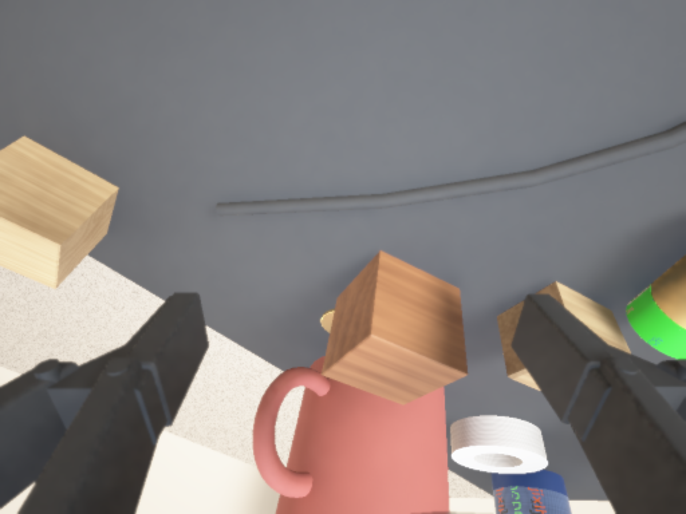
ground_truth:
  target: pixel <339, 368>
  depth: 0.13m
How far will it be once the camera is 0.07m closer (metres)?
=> It works out to 0.06m.
